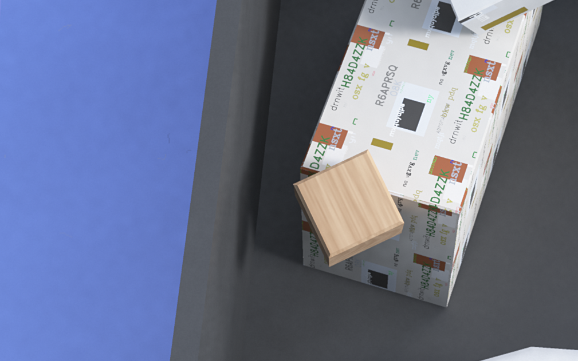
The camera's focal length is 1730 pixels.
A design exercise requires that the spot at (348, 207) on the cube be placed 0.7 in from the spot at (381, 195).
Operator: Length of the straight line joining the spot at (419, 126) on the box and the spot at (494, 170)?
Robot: 4.1 in
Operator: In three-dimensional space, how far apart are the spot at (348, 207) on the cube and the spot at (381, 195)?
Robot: 0.5 in
